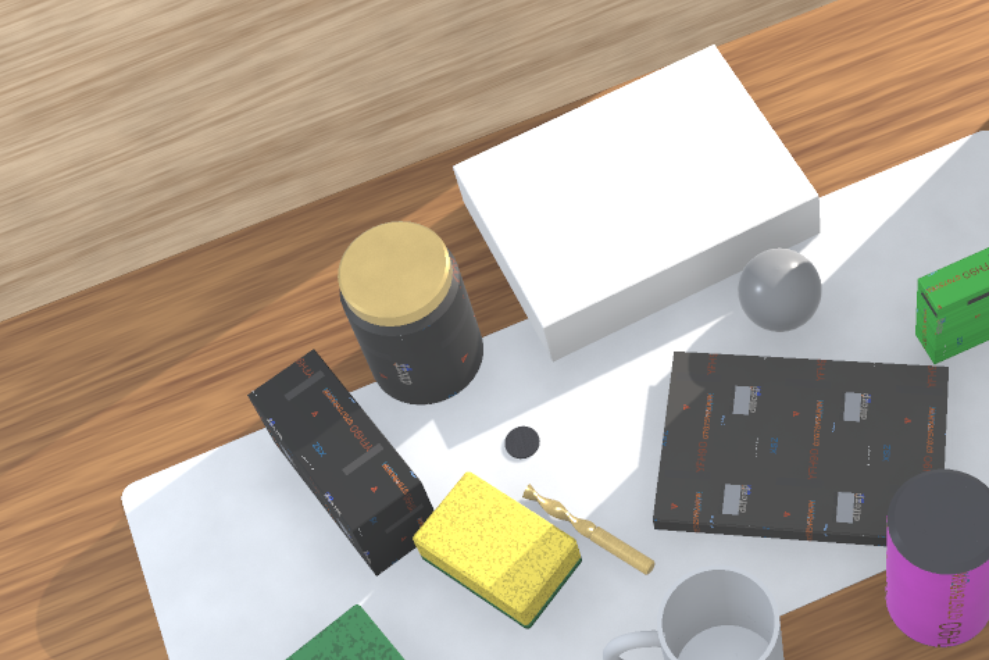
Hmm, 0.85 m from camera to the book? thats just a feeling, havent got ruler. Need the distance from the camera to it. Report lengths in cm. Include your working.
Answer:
Real size ≈ 18.2 cm
Edges: (663, 441), (943, 458)
Apparent size = √((943 − 663)² + (458 − 441)²) = 281 px
Focal length ≈ 1930 px
Distance from the camera = focal length × real size ÷ apparent size = 1930 × 18.2 ÷ 281 = 125.0 cm
